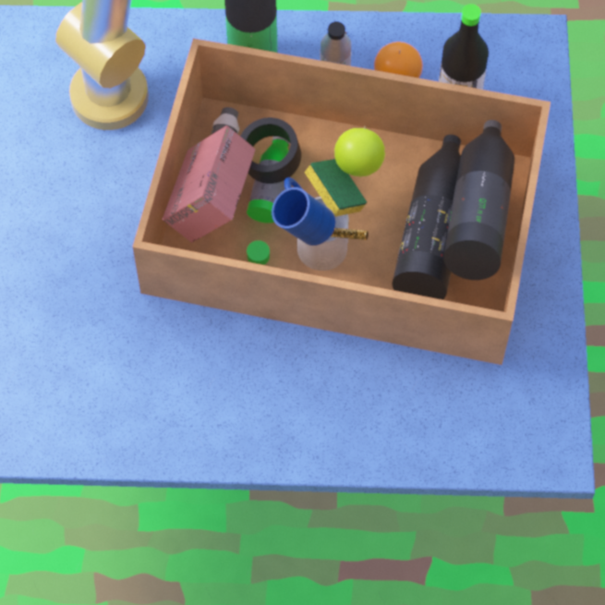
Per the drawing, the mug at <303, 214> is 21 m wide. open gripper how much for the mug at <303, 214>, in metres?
Roughly 0.07 m. The 21 m figure must have the wrong number or unit.
